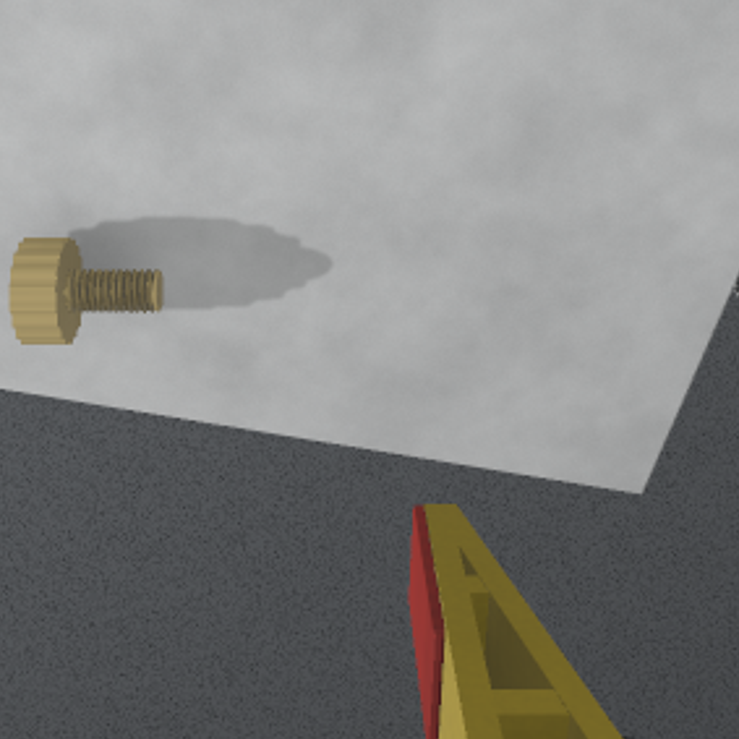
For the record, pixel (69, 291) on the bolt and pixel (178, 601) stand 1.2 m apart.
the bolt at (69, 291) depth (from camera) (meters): 0.44
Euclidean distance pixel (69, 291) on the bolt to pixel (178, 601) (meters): 1.2
